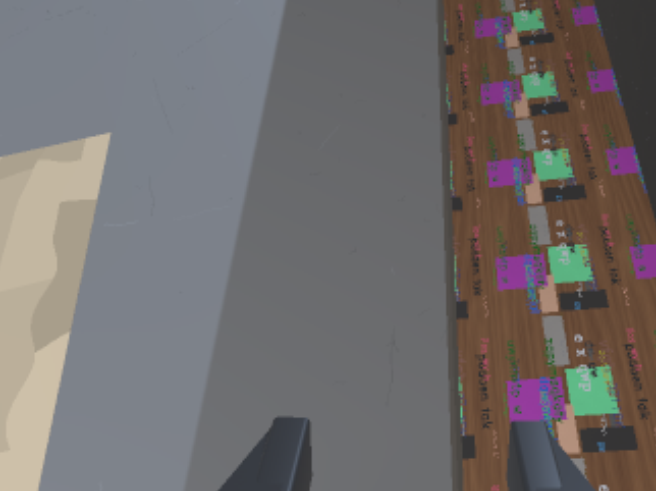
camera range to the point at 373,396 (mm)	294
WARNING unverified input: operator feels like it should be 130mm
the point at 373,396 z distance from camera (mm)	294
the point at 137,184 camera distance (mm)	408
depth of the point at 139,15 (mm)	517
